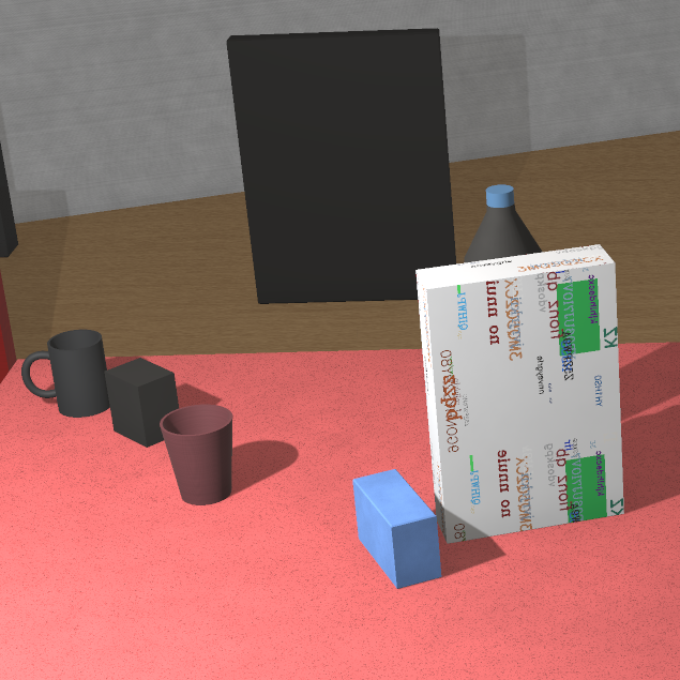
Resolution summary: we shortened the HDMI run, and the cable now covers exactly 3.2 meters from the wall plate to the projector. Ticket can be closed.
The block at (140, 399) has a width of 0.08 meters.
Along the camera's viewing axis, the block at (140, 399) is 2.27 meters out.
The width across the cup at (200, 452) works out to 0.07 meters.
